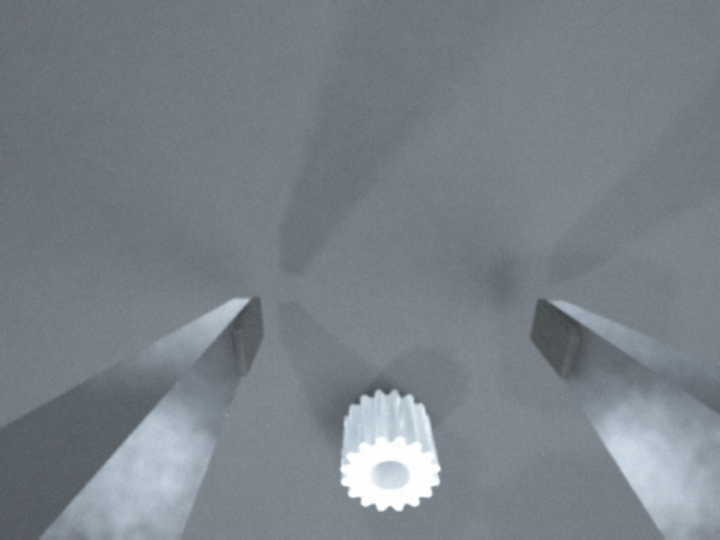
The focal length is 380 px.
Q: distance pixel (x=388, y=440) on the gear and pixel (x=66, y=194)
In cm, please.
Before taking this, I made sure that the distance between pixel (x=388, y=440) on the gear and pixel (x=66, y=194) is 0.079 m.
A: 7.9 centimetres
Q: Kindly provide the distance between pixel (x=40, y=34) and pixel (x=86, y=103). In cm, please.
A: 1.2 centimetres
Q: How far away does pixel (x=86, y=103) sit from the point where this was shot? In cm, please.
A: 6.7 centimetres
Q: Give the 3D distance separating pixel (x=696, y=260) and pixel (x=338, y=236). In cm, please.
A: 7.2 centimetres
